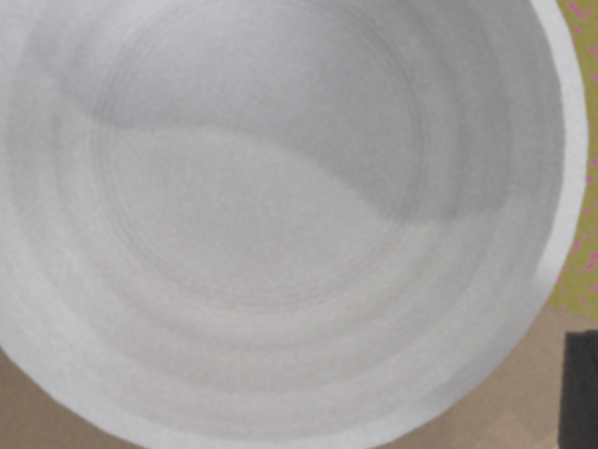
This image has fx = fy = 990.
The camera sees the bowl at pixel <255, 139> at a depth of 15 cm.
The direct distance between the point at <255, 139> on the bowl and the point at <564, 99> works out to 5 cm.
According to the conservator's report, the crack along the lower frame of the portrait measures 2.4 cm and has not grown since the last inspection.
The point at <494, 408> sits 15 cm from the camera.
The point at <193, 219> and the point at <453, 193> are 4 cm apart.
